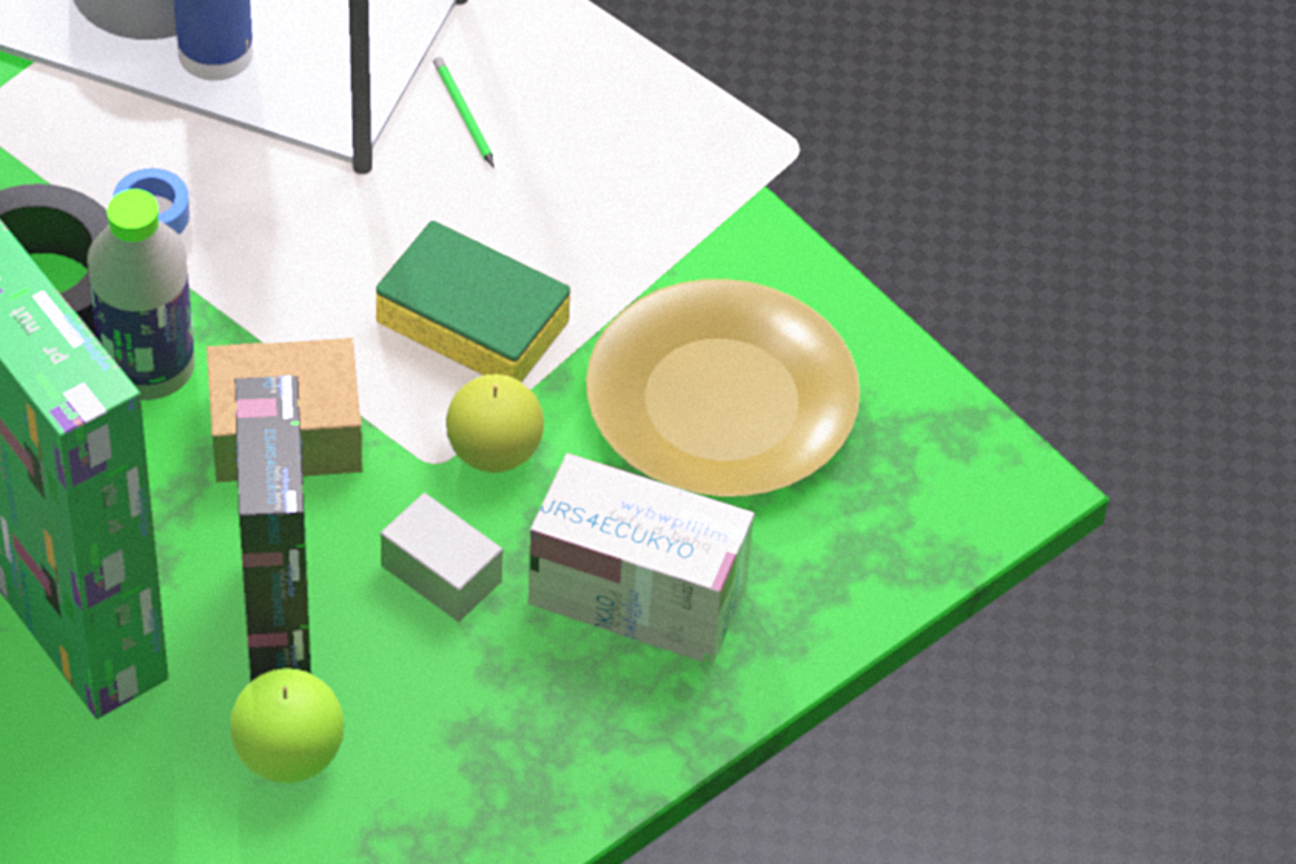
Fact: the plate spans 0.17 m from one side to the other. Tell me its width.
0.17 m.
